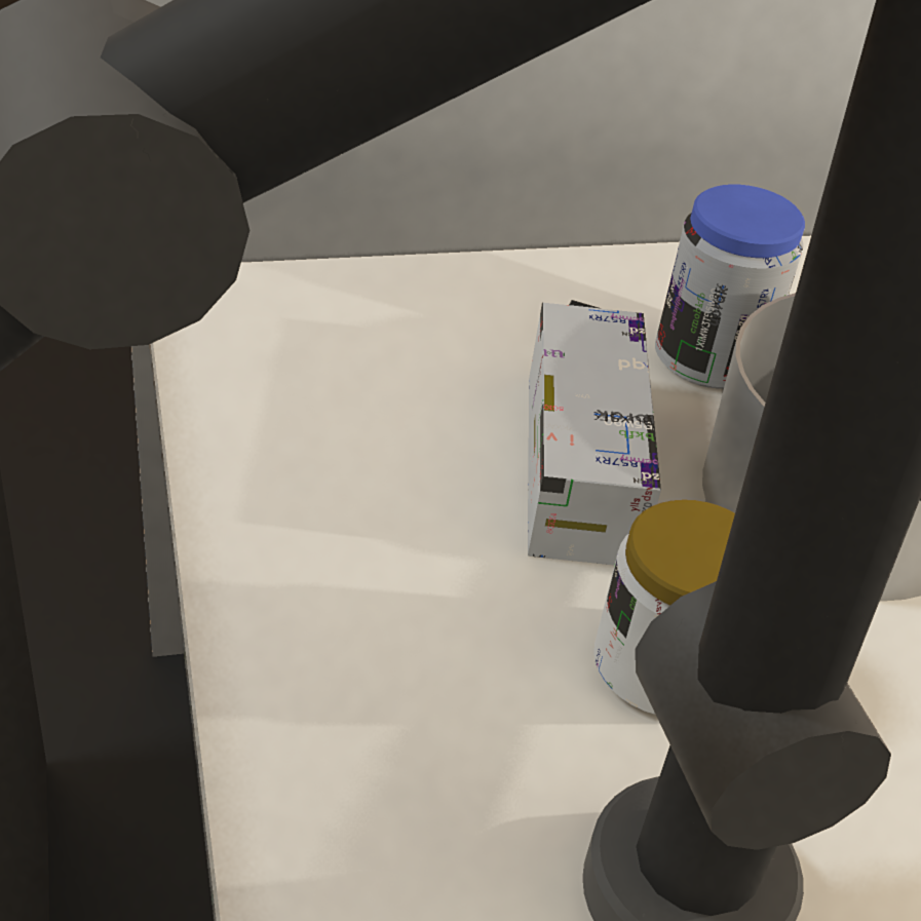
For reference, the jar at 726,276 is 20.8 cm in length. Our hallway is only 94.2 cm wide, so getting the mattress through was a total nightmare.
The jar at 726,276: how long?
20.8 cm

